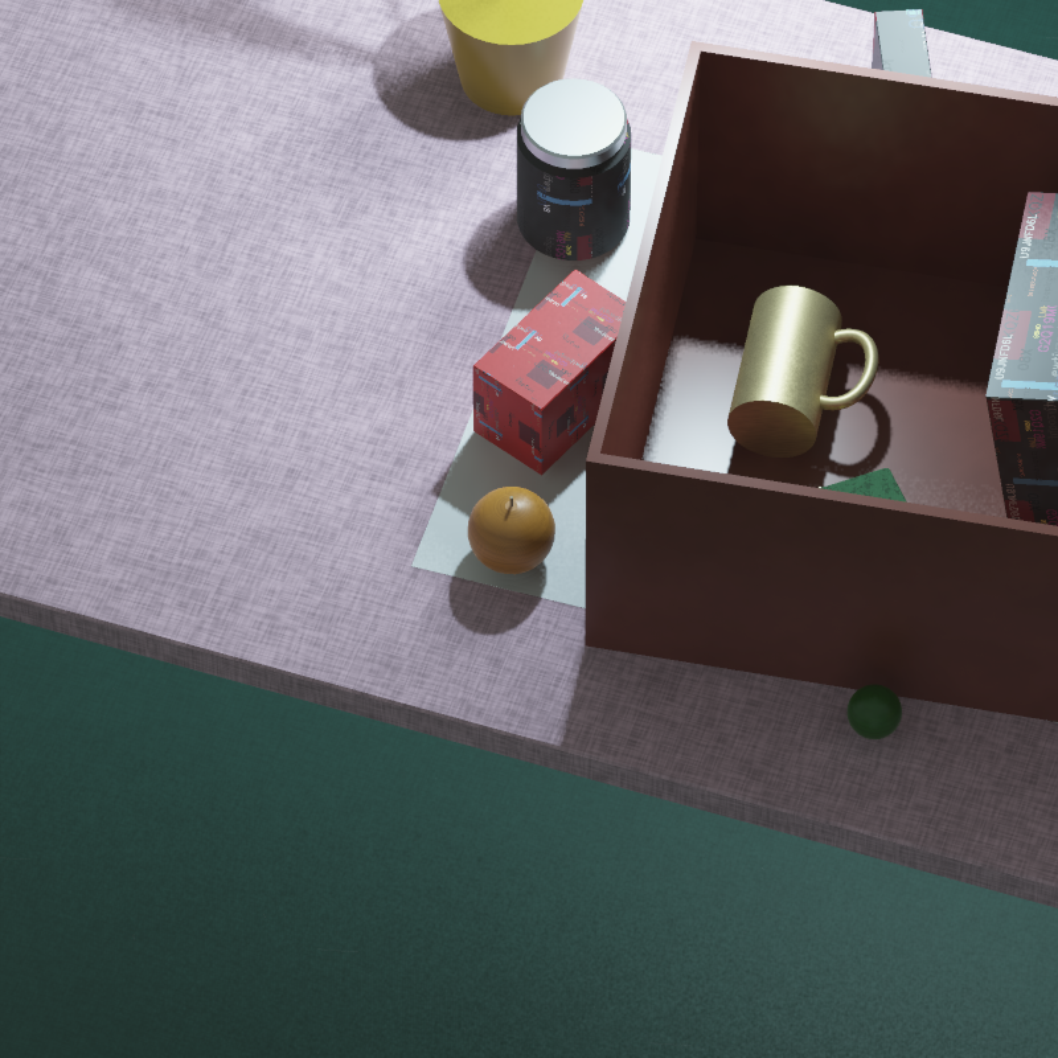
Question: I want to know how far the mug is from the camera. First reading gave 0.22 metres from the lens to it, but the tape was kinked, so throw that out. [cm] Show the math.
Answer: True size ≈ 9.6 cm
Edge pixels: (741, 361), (867, 391)
Size in pixels = √((867 − 741)² + (391 − 361)²) = 130 px
Focal length ≈ 6890 px
Distance from the camera = focal length × true size / size in pixels = 6890 × 9.6 / 130 = 508.8 cm
